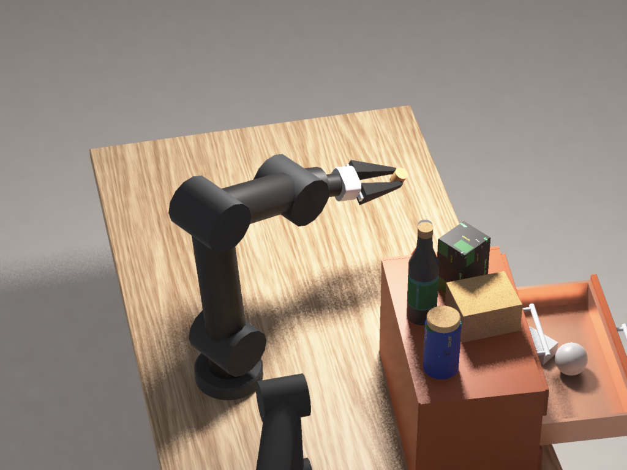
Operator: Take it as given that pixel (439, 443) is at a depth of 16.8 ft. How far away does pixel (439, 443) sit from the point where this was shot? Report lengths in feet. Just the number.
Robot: 16.8
